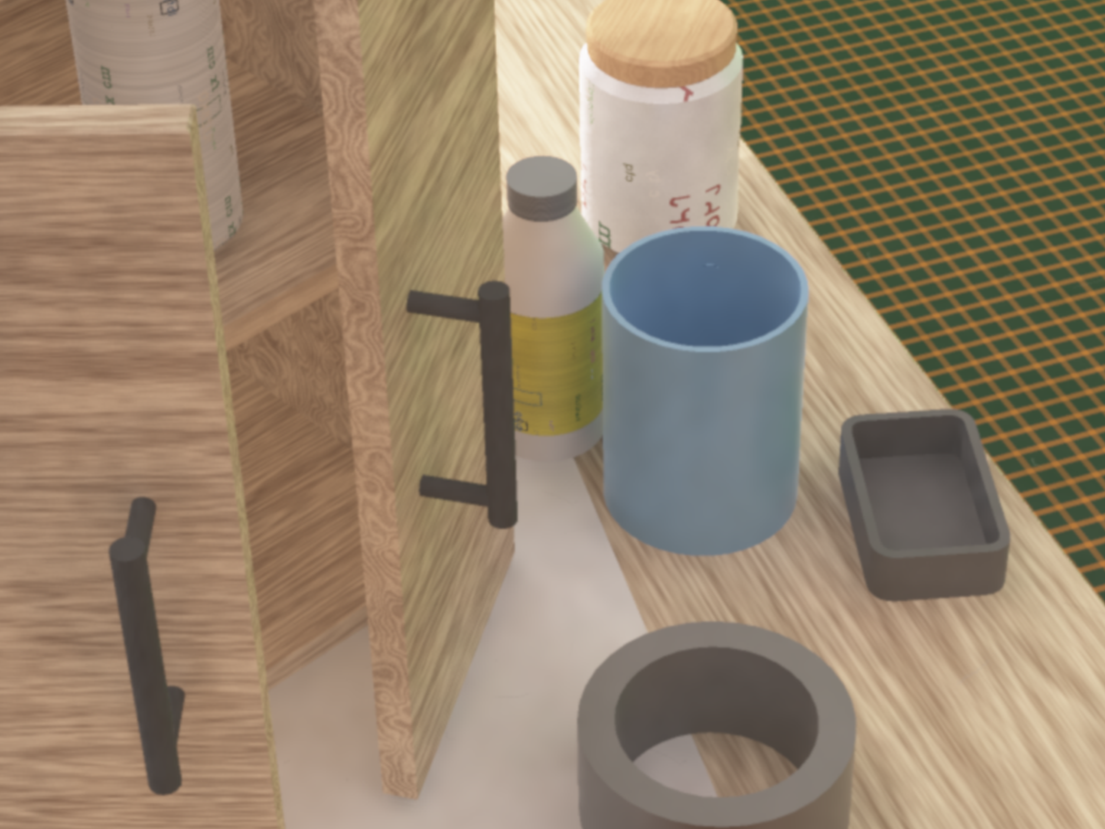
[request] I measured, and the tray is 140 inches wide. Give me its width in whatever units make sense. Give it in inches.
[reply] Roughly 2.5 inches. The 140 inches figure must have the wrong number or unit.
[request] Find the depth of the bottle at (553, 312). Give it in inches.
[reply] 43.8 inches
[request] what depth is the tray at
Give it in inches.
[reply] 44.7 inches
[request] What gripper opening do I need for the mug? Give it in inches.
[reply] 3.2 inches
